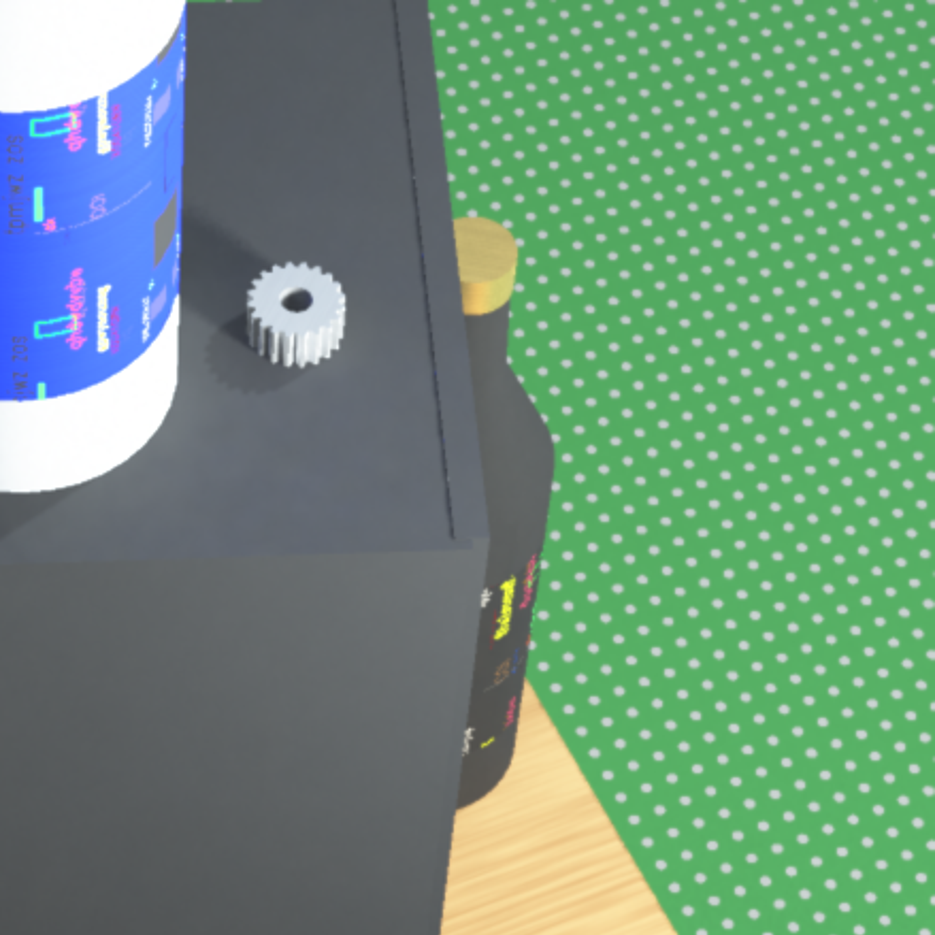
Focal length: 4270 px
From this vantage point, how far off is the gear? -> 119.6 cm
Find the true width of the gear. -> 2.7 cm
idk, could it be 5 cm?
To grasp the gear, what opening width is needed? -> 2.7 cm
